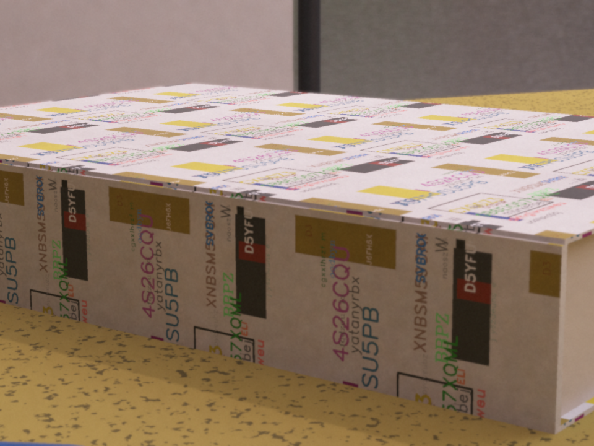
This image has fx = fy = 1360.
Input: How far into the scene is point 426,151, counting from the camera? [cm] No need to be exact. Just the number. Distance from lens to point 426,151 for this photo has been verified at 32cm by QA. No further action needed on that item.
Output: 32
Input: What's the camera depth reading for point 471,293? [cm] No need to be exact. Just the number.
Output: 24
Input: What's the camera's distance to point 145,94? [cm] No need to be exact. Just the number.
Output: 44
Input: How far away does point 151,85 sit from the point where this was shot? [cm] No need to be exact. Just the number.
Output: 314
